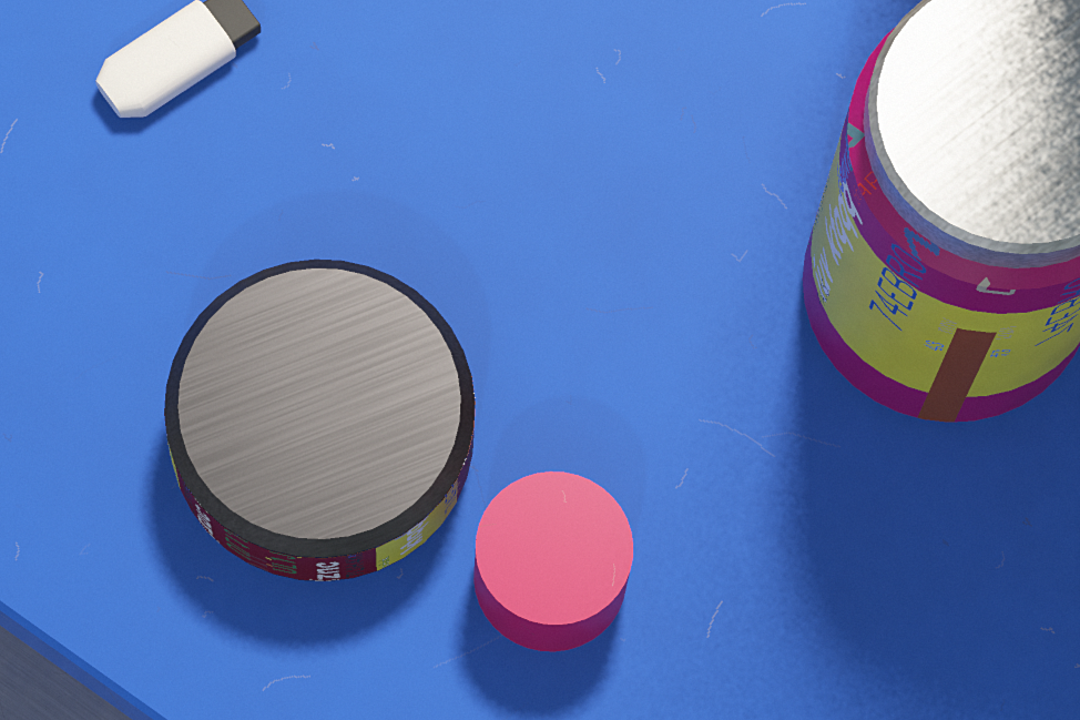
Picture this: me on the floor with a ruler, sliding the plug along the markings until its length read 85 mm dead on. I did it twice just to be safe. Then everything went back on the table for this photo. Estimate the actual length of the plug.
85 mm
